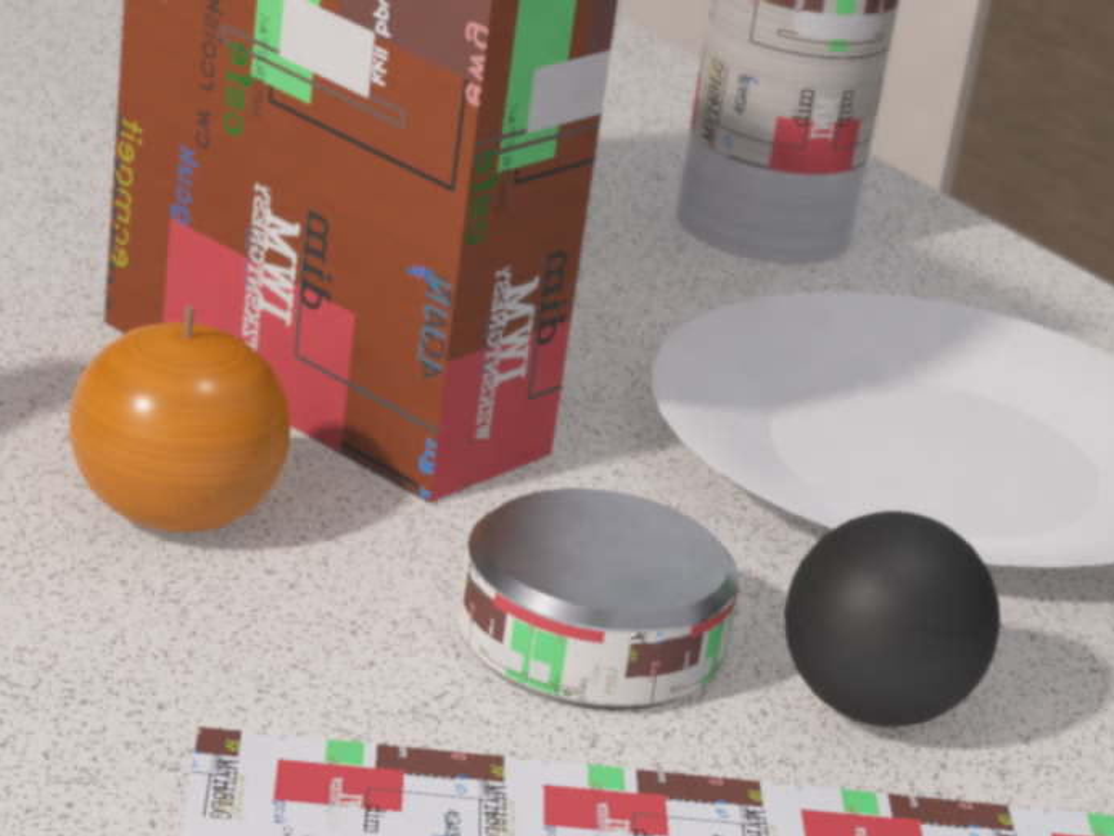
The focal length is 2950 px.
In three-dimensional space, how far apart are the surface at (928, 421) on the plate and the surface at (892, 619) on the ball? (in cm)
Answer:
24.3 cm
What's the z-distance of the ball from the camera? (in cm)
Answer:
87.6 cm
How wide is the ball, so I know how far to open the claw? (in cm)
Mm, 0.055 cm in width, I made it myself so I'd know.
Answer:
0.055 cm can't be right. It looks like about 6.5 cm.
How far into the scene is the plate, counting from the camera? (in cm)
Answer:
110.6 cm
